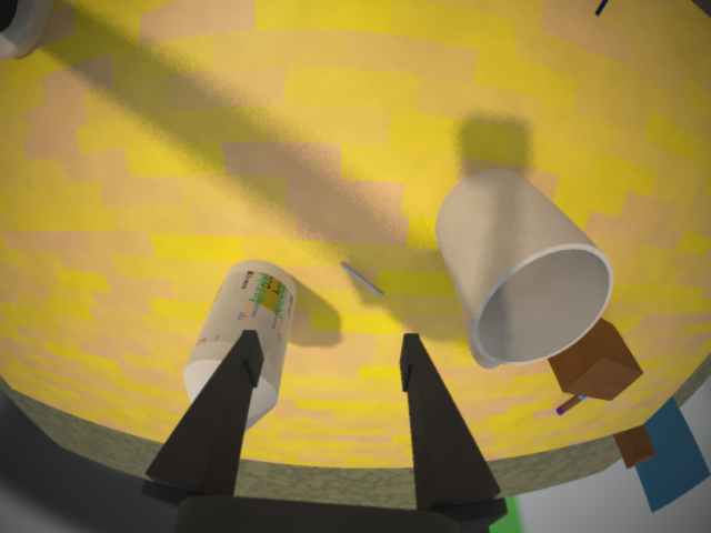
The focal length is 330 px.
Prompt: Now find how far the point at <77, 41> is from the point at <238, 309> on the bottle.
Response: About 9 inches.

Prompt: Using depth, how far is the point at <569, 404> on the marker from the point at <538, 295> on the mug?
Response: About 13 inches.

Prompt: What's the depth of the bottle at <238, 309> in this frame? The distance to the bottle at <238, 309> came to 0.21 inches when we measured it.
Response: About 8 inches, going by the photo. Is 0.21 inches a typo?

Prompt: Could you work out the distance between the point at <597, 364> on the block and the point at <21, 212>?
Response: About 22 inches.

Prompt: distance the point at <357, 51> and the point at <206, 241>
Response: About 7 inches.

